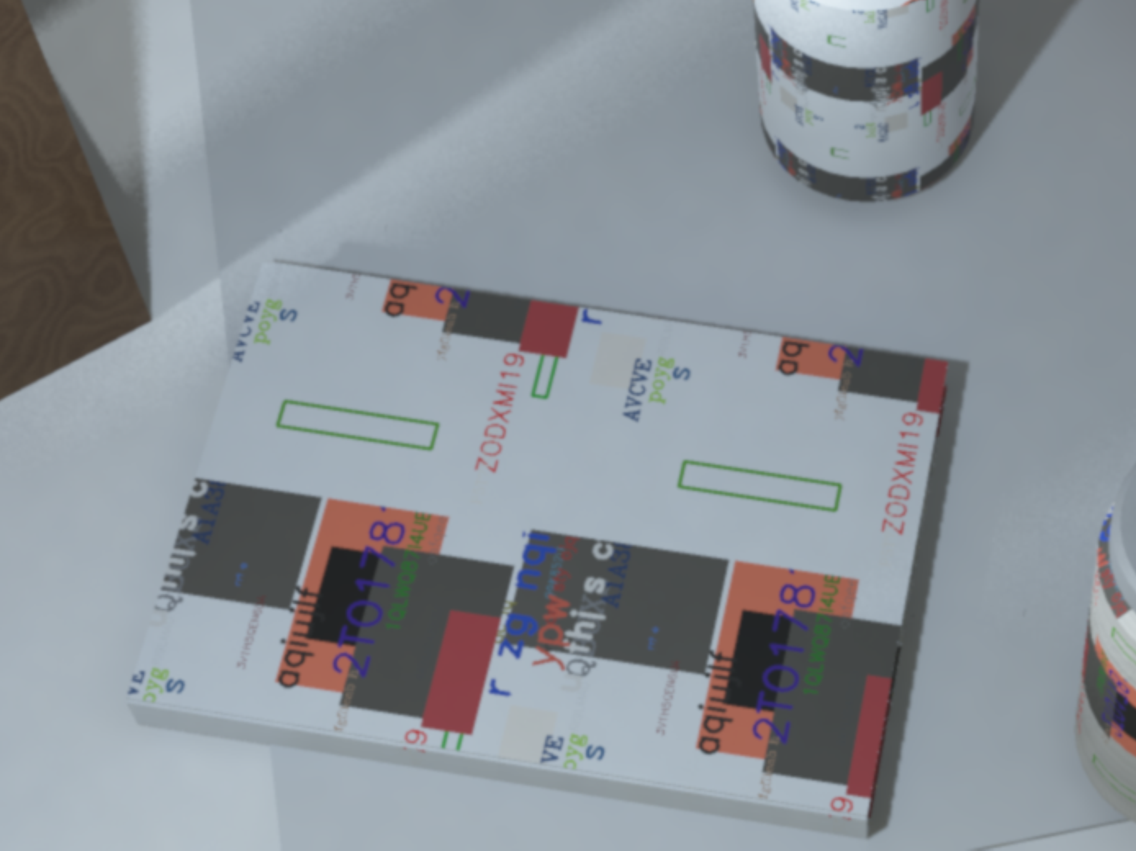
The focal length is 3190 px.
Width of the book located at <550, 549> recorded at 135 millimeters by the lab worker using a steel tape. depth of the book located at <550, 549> 848 millimeters
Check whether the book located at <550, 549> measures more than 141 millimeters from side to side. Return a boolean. false
